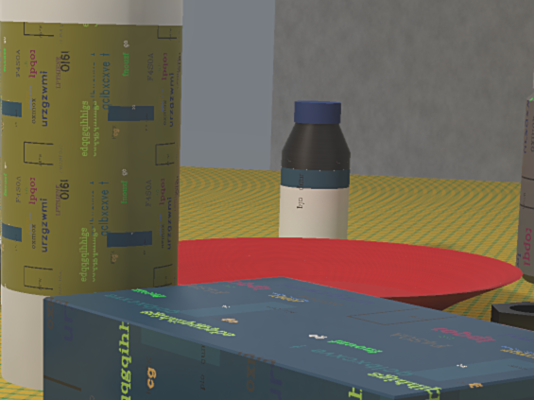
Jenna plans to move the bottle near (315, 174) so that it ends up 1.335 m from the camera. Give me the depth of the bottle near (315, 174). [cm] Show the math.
Physical size: about 4.3 cm
Endpoints: (281, 168), (349, 170)
Size in pixels = sqrt((349 - 281)^2 + (170 - 168)^2) = 68 px
Focal length: about 1690 px
Depth = focal length * physical size / size in pixels = 1690 * 4.3 / 68 = 106.9 cm
